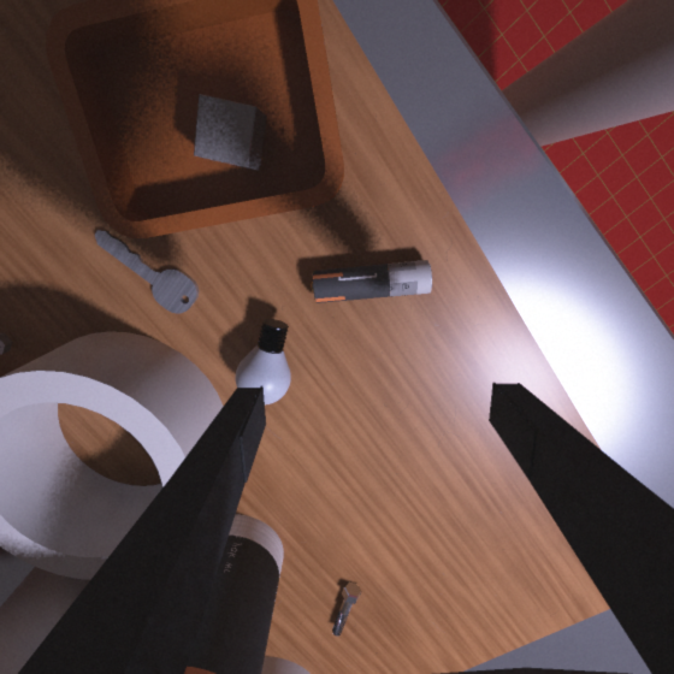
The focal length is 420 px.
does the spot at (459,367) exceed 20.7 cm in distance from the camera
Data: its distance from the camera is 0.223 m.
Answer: yes
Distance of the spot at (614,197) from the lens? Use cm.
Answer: The camera is 92.9 cm from the spot at (614,197).
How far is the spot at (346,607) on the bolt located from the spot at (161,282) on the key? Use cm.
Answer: I get 23 cm.
